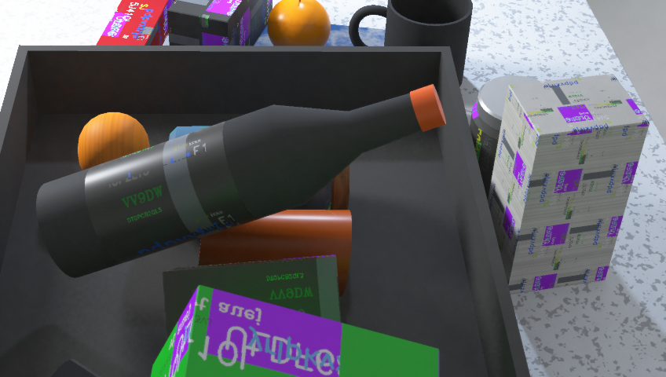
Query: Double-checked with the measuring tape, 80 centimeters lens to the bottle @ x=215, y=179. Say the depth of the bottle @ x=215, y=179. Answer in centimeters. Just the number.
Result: 80
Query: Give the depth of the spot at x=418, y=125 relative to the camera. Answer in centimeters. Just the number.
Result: 80
